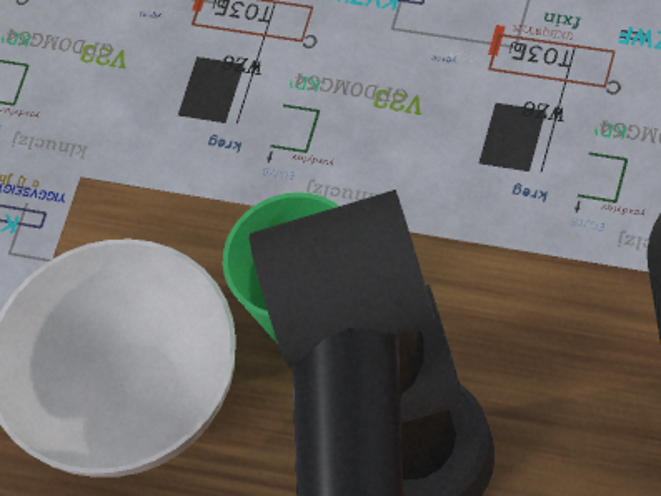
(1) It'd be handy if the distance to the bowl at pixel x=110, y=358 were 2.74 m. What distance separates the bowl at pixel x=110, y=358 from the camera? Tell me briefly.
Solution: Roughly 1.67 m.
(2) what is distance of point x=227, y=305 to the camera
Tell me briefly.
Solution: It's roughly 1.61 m from the lens.
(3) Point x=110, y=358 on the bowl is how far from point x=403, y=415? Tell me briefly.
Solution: roughly 0.26 m
